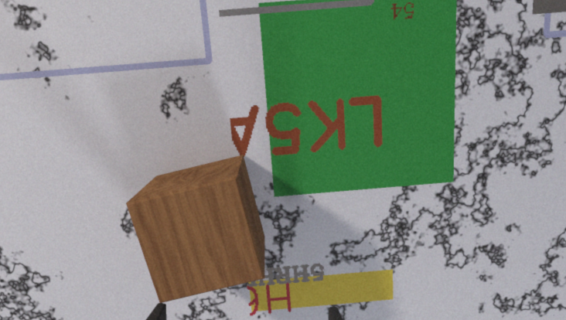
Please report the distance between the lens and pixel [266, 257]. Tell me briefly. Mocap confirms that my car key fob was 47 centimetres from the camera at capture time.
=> The camera is 21.9 centimetres from pixel [266, 257].
